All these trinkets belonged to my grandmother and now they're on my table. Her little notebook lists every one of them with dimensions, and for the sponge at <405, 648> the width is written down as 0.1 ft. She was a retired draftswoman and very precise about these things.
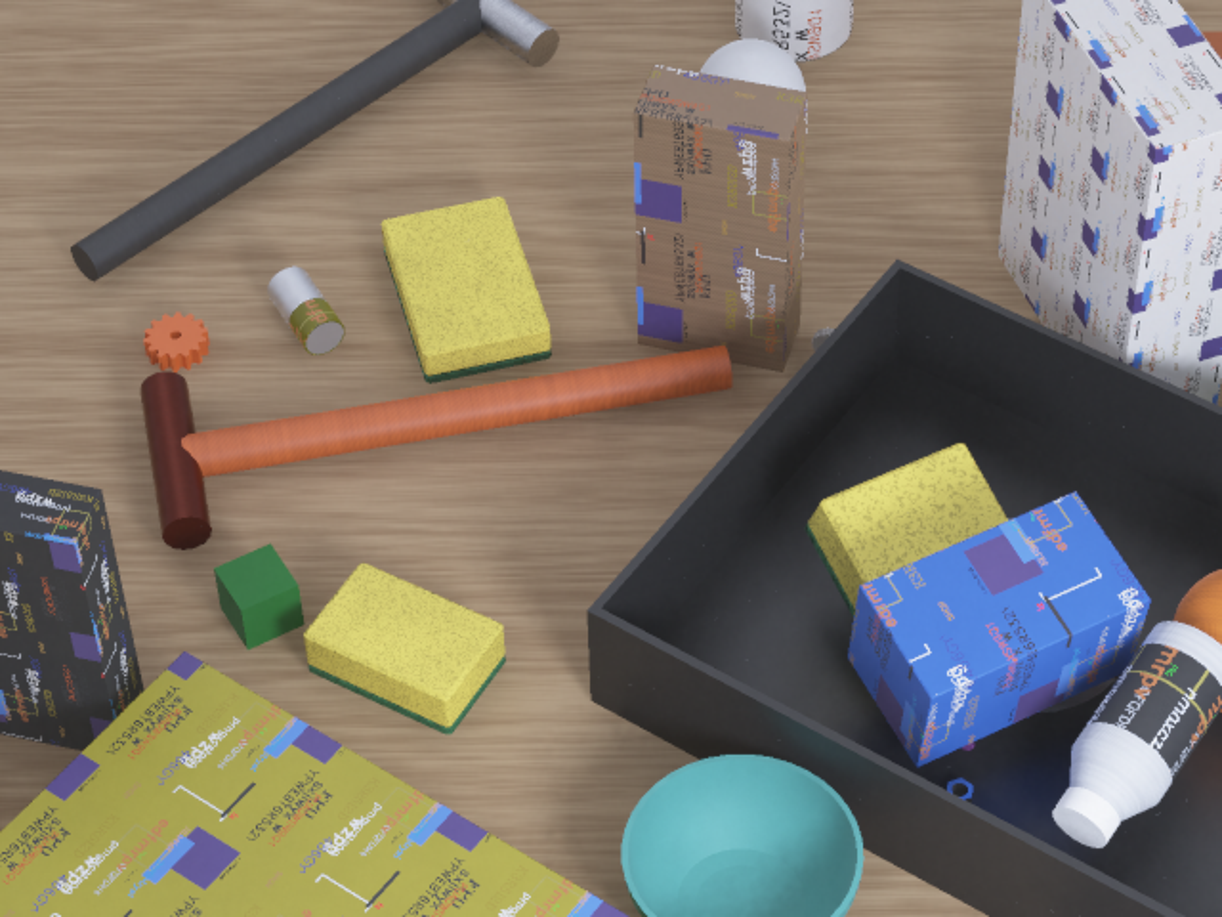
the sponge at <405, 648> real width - 0.1 ft
